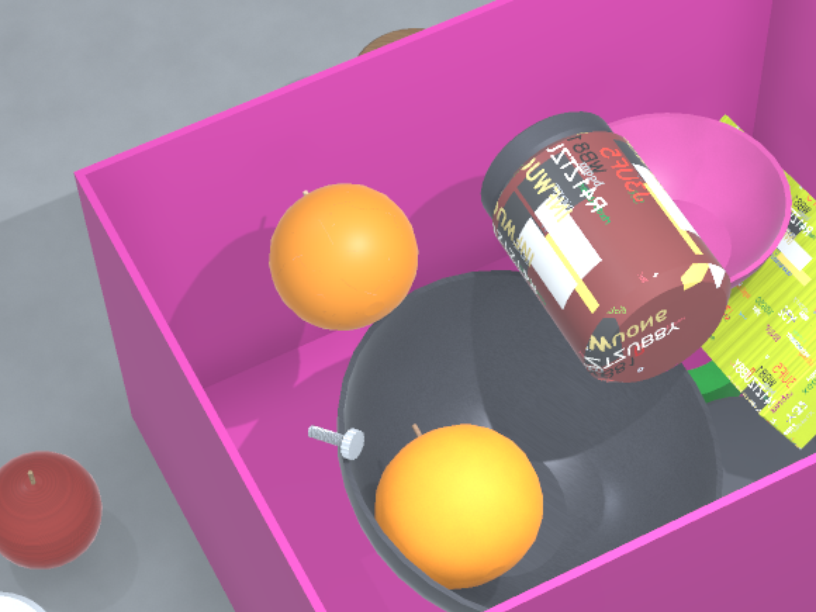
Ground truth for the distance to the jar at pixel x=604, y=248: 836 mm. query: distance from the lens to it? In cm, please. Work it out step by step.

Depth ≈ 83.6 cm, as given
There's nothing to calculate: the depth is 83.6 cm.
